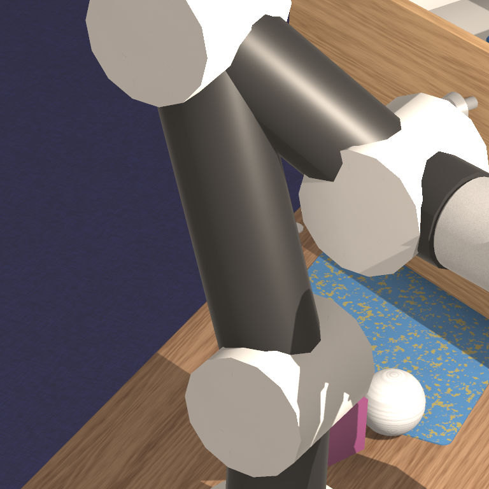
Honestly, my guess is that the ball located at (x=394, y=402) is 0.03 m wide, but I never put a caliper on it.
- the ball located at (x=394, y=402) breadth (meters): 0.05
